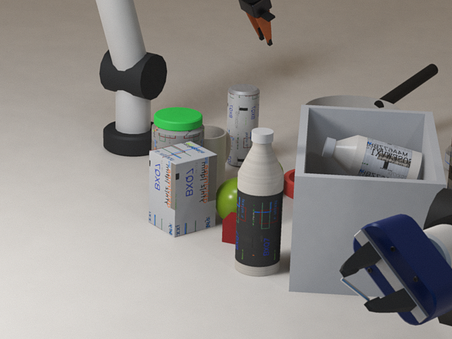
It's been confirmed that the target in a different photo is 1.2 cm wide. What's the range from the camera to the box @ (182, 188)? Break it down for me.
Physical span ≈ 10.0 cm
Edge pixels: (149, 188), (215, 189)
Apparent span = sqrt((215 - 149)^2 + (189 - 188)^2) = 66 px
Focal length ≈ 1350 px
Distance from the camera = focal length * physical span / apparent span = 1350 * 10.0 / 66 = 204.5 cm
